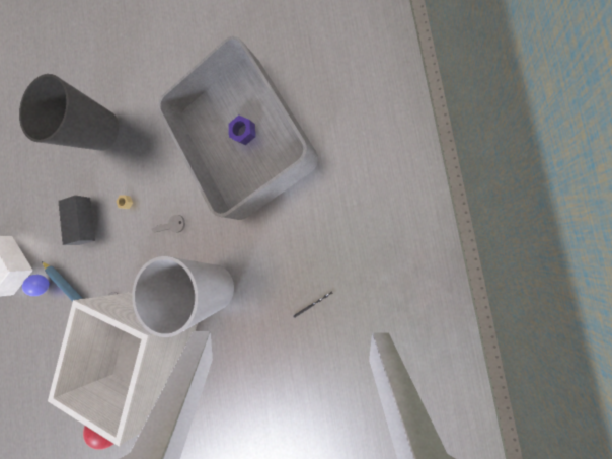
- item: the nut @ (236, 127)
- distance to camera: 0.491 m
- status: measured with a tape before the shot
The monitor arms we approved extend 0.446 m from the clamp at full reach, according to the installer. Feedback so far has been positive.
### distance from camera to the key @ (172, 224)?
0.526 m.

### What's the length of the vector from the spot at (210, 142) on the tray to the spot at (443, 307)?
0.385 m.

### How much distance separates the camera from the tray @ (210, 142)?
0.514 m.

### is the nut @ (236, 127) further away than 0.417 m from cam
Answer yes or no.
Yes.

